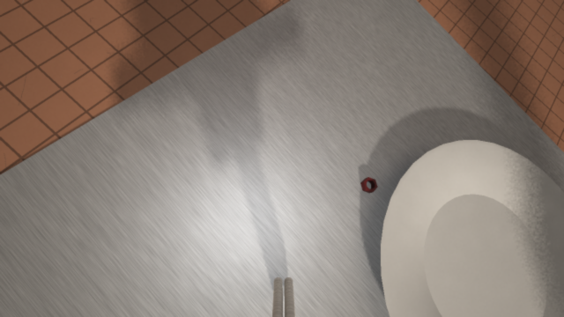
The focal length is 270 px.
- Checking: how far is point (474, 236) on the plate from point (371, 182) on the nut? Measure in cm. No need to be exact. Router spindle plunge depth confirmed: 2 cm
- 9 cm
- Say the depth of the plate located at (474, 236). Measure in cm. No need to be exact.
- 20 cm
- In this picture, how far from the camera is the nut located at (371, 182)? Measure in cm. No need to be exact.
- 19 cm
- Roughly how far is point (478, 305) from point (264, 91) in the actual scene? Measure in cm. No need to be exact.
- 21 cm
